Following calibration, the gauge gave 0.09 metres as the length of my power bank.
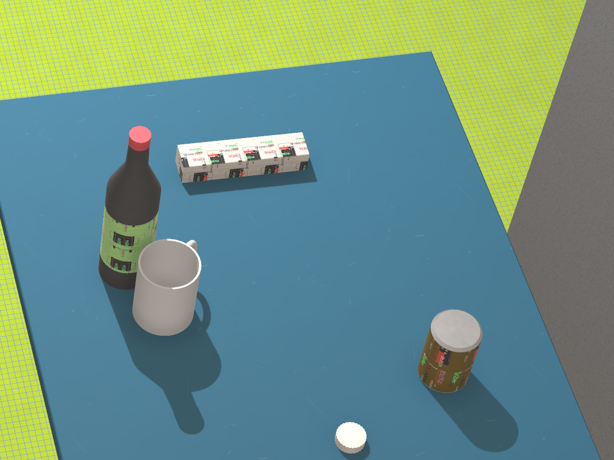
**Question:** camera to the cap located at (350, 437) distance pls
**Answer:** 2.95 metres

